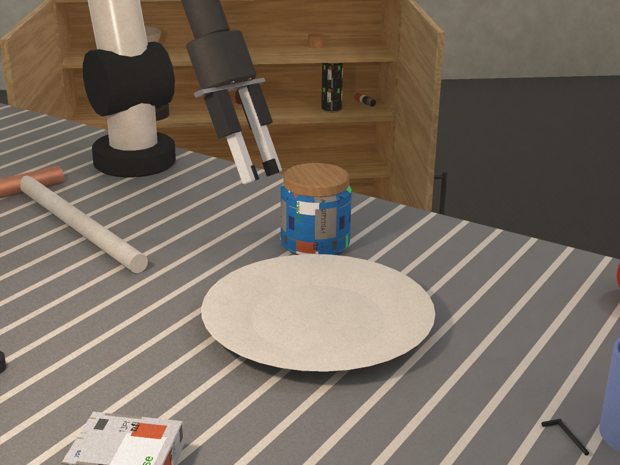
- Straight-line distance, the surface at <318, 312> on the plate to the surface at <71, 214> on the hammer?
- 0.389 meters.
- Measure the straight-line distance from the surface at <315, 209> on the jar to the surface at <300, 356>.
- 0.24 meters.
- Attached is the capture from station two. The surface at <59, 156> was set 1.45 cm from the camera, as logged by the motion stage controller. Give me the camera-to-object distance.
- About 1.45 meters, going by the photo. Is 1.45 cm a typo?
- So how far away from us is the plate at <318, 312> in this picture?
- 1 meter.
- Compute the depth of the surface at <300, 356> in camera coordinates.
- 0.911 meters.
